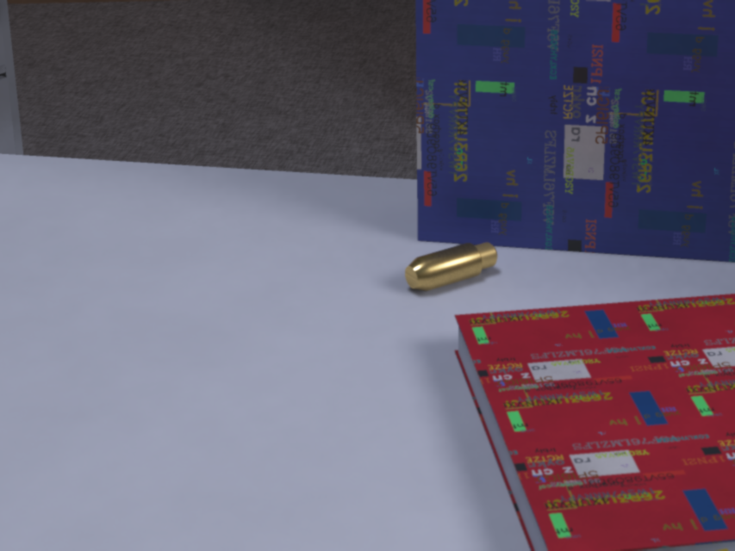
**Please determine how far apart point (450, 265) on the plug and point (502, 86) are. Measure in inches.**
4.1

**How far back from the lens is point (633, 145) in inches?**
38.8

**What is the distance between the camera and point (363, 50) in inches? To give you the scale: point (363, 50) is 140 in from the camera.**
140

